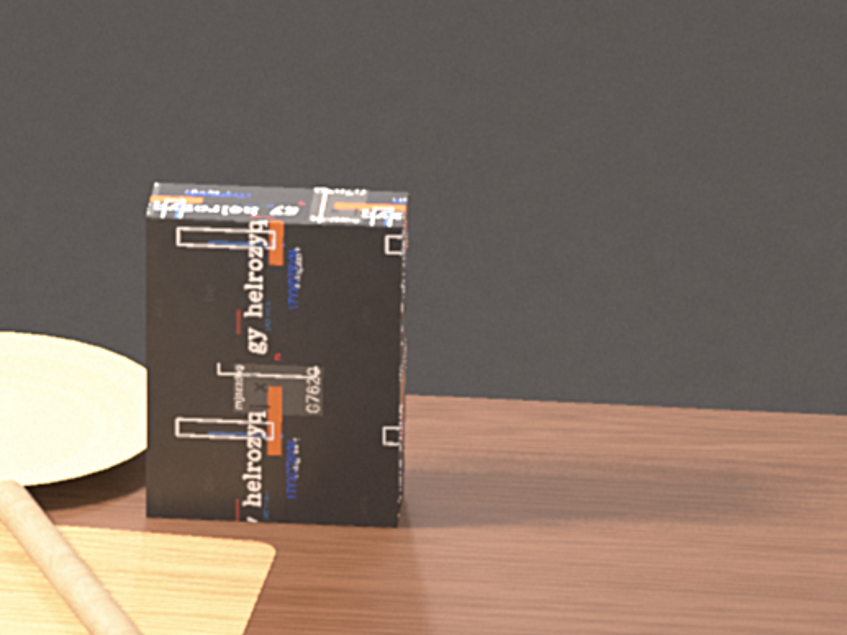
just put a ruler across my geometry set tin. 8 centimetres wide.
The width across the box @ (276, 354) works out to 16 centimetres.
